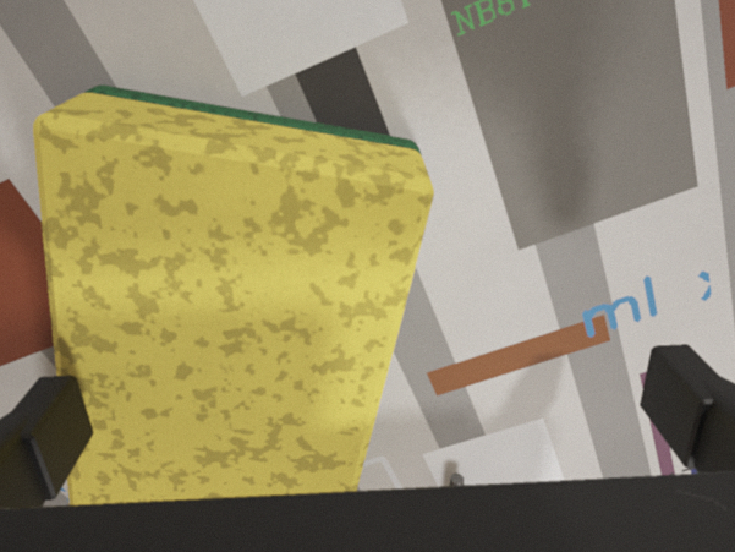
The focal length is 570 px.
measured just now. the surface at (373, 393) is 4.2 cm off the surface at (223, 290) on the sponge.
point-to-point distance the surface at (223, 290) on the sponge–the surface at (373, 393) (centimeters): 4.2
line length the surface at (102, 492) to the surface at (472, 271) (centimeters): 11.1
